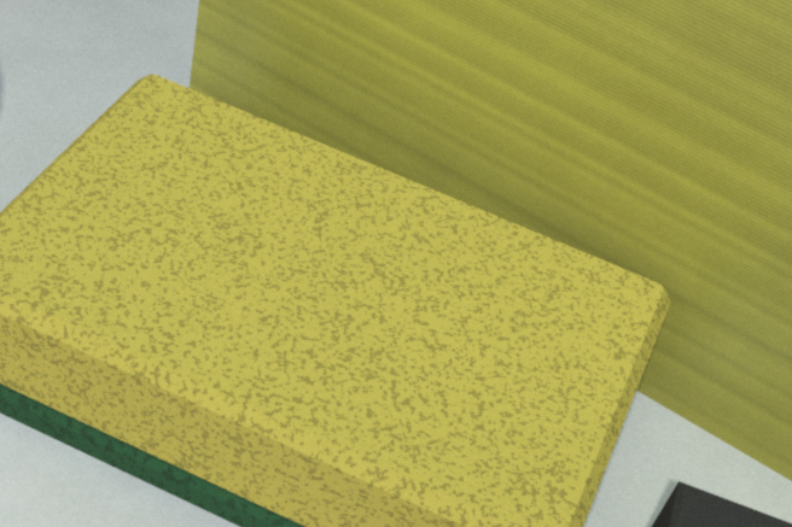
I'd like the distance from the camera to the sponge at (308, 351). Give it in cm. Roughly 19 centimeters from the viewpoint.
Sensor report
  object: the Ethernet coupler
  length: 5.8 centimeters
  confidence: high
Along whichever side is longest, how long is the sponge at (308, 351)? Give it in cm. That's around 10 centimeters.
